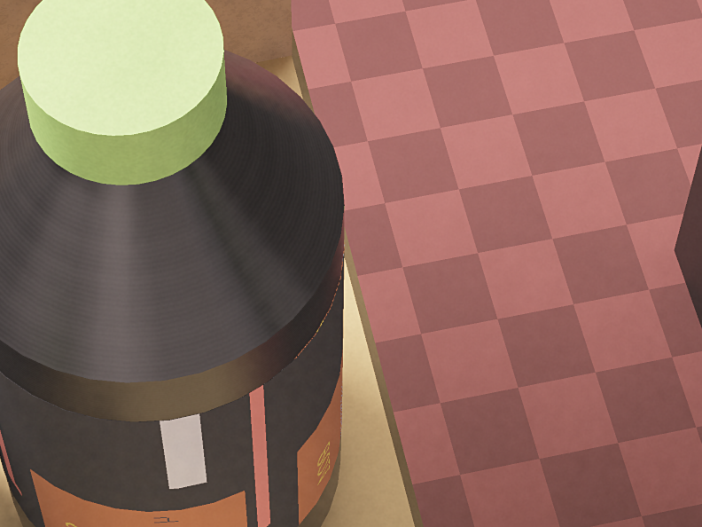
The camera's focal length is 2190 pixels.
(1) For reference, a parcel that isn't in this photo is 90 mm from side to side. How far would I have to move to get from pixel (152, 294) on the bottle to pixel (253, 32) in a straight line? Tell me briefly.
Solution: Around 153 mm.
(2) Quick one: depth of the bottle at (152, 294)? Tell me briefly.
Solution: Maybe 330 mm.
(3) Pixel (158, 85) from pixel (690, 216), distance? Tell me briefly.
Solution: 1158 mm
